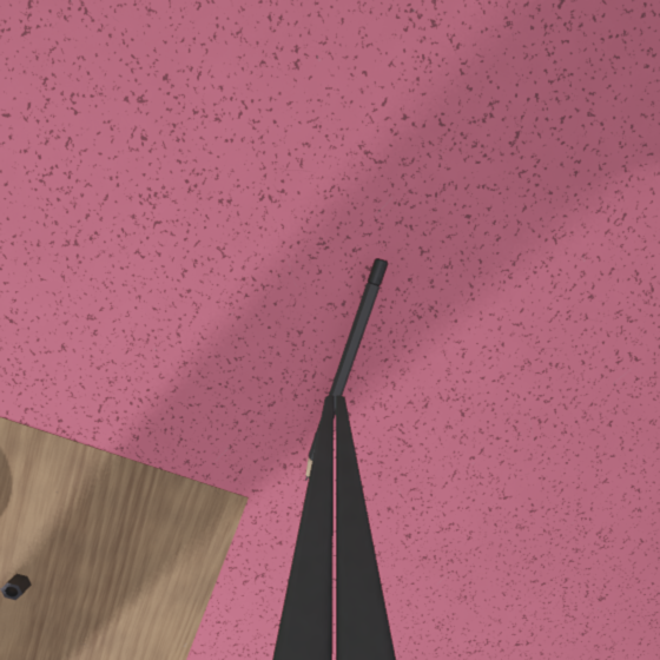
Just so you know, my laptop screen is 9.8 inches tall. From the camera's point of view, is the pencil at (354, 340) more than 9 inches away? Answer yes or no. no
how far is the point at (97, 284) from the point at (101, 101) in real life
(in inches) roughly 3.7 inches
